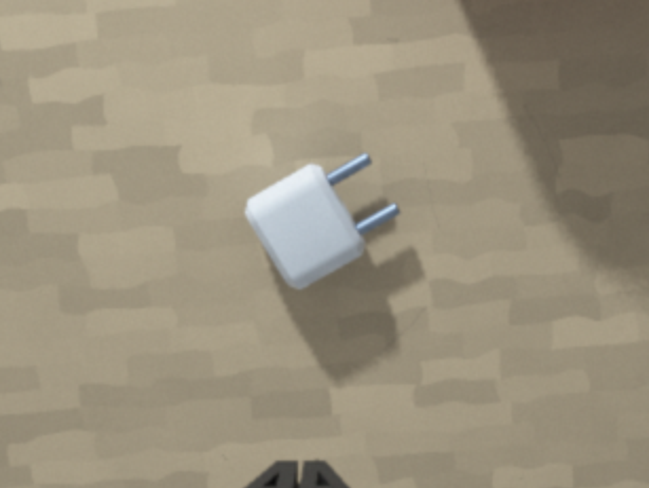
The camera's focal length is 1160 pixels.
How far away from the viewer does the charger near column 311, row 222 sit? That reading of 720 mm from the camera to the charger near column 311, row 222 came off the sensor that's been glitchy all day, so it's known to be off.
376 mm
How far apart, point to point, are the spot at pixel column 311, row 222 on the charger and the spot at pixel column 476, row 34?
81 mm
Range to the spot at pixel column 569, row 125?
384 mm
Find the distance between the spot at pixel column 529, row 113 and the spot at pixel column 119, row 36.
135 mm
